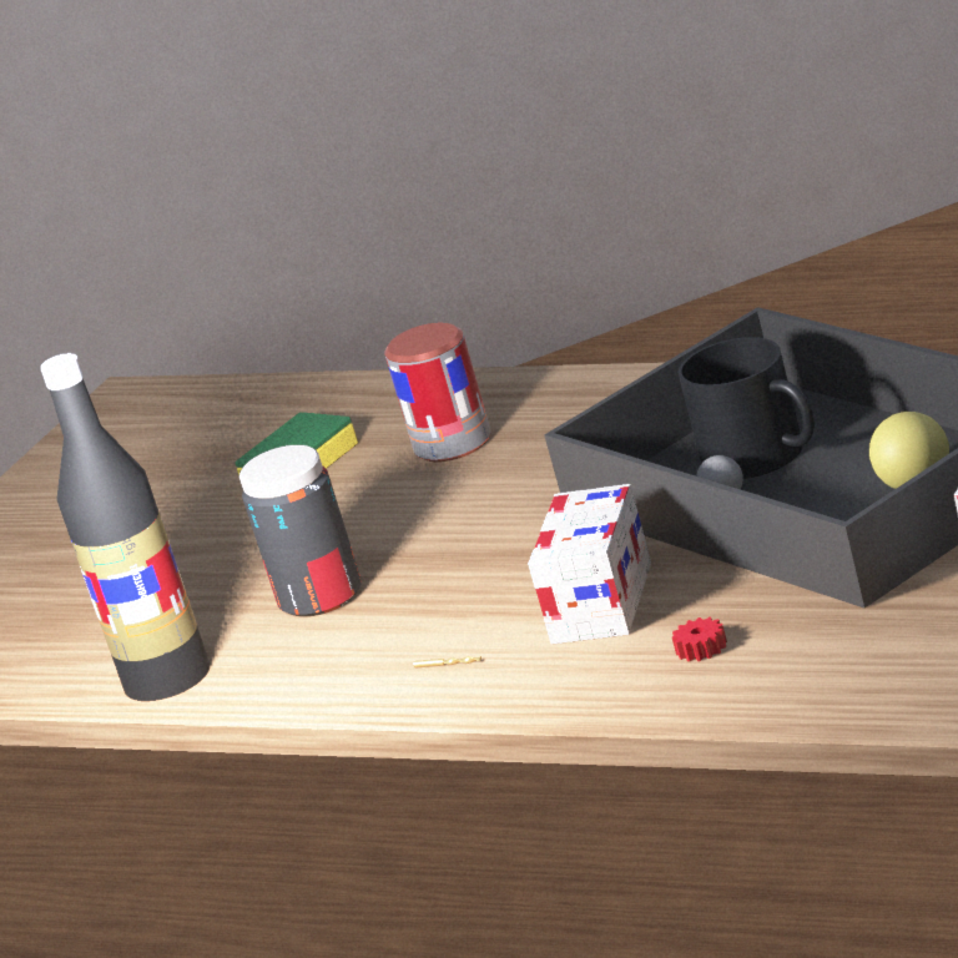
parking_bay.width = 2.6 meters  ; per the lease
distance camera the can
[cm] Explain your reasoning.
Actual span ≈ 7.2 cm
Edge pixels: (400, 403), (475, 381)
Span in pixels = sqrt((475 - 400)^2 + (403 - 381)^2) = 78 px
Focal length ≈ 3460 px
Depth = focal length * actual span / span in pixels = 3460 * 7.2 / 78 = 319.4 cm
